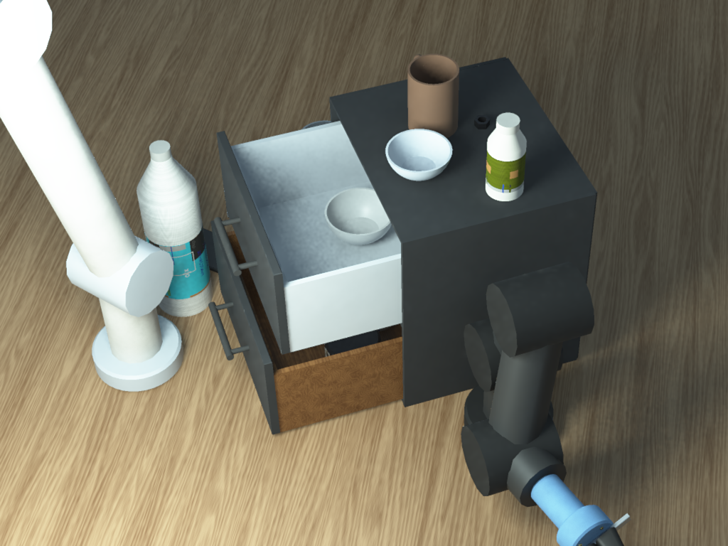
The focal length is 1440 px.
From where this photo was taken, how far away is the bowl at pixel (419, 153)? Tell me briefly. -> Its depth is about 6.5 ft.
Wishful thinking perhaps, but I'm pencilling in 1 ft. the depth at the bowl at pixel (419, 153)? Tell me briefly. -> Depth: 6.5 ft.
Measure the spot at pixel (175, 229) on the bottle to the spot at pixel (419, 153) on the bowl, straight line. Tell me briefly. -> Straight line: 1.3 ft.
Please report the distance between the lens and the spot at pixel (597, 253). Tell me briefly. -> I'd say 7.6 ft.
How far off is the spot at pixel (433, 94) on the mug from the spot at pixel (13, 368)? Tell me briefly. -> ~2.5 ft
